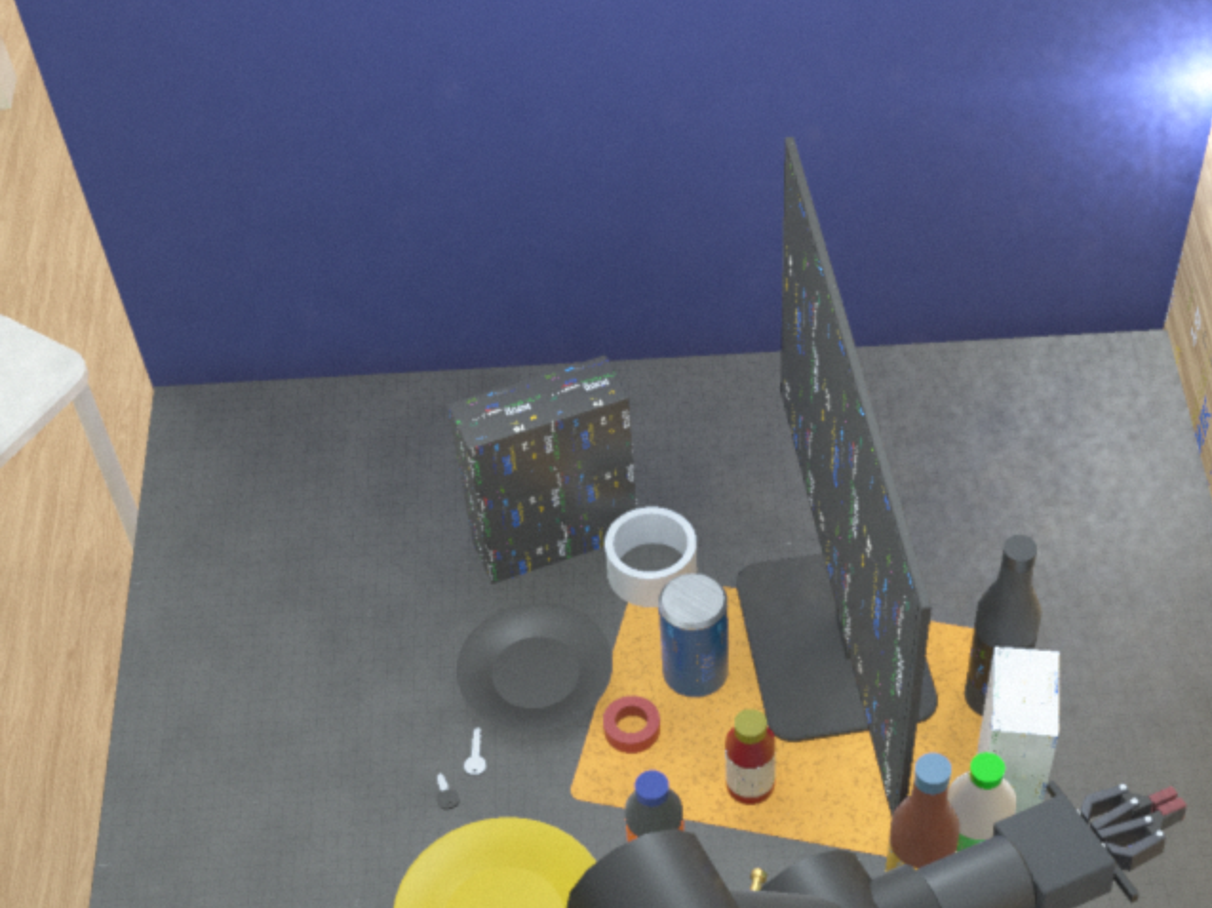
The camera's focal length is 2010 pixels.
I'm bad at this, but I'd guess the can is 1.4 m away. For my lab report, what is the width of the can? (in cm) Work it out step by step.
Depth: about 190.3 cm
Endpoints: (661, 635), (727, 635)
Size in pixels = 727 - 661 = 66 px
Actual size = depth * size in pixels / focal length = 190.3 * 66 / 2010 = 6.2 cm
